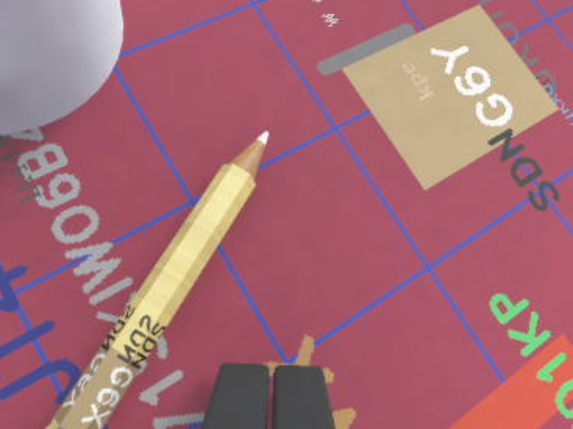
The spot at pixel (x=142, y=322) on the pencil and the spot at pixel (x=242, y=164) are 45 mm apart.
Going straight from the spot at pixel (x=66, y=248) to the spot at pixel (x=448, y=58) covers 129 mm.
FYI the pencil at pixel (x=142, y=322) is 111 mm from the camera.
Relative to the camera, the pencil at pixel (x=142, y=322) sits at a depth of 111 mm.
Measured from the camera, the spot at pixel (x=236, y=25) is 148 mm away.
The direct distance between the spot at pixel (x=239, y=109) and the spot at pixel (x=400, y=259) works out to 62 mm.
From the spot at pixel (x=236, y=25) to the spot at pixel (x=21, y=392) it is 113 mm.
